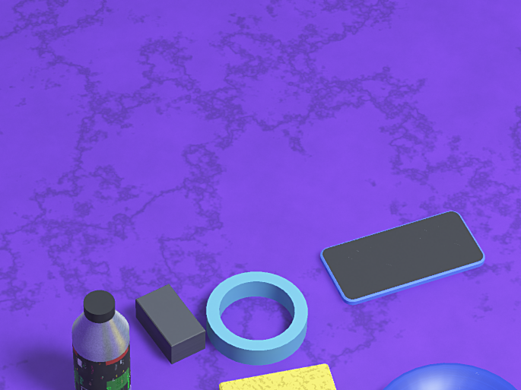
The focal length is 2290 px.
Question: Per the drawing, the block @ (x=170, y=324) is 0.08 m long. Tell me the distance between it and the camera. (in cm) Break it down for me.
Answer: Physical size ≈ 8.0 cm, as given
Edges: (147, 293), (193, 353)
Apparent size = √((193 − 147)² + (353 − 293)²) = 76 px
Depth = focal length × physical size ÷ apparent size = 2290 × 8.0 ÷ 76 = 241.1 cm
